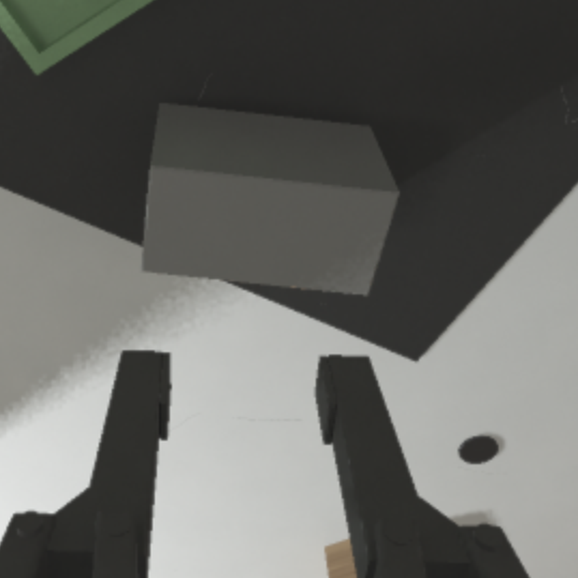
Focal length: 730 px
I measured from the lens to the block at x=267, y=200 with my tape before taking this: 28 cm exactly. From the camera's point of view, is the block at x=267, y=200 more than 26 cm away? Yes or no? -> Yes.
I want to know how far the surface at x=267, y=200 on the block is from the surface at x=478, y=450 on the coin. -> 26 cm.
